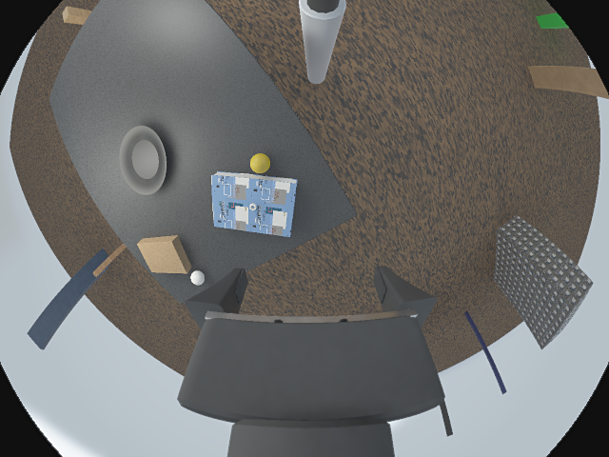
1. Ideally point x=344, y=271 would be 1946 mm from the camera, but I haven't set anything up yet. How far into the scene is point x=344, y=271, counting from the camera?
1448 mm
